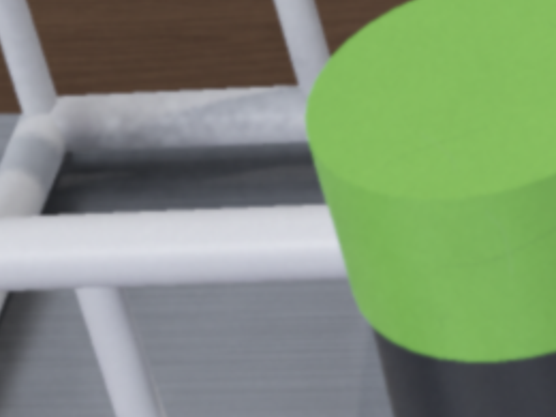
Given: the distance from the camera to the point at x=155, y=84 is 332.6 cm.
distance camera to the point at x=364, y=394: 127.8 cm
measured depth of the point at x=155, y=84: 332.6 cm
